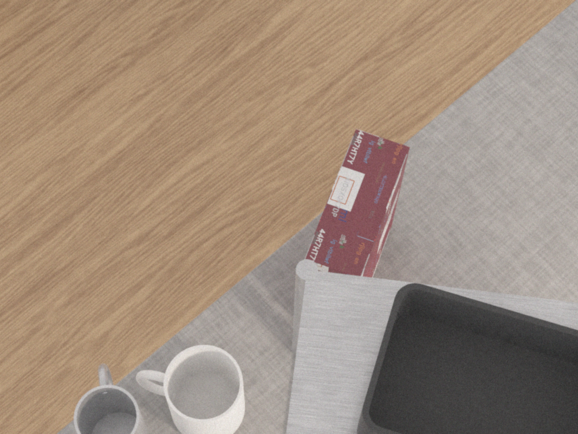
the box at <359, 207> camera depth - 50.4 in
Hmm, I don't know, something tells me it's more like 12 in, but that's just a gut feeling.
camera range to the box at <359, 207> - 50.4 in
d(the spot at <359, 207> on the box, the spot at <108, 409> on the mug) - 14.7 in
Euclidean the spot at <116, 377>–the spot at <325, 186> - 21.3 in
